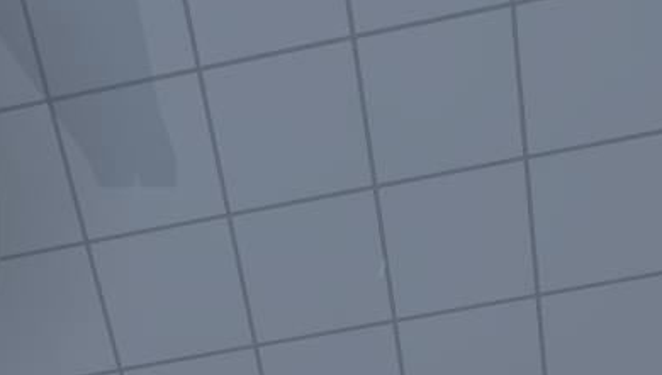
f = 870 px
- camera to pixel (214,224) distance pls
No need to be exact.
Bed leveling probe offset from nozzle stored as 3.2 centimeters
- around 22 centimeters
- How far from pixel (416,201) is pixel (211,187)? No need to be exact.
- around 5 centimeters
